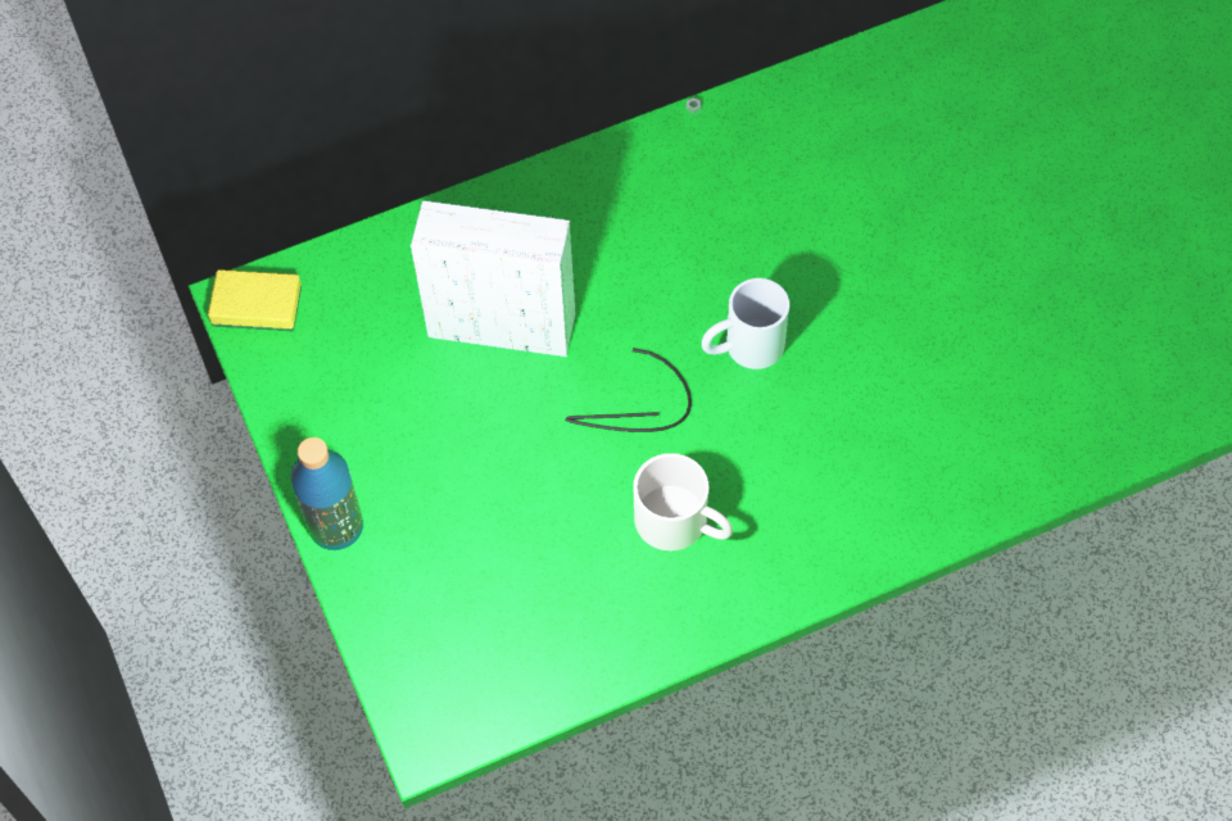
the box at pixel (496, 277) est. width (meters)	0.17
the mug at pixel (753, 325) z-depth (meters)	2.47
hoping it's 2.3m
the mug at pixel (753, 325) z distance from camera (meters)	2.47
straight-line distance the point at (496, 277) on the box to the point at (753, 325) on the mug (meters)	0.33
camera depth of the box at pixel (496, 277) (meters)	2.32
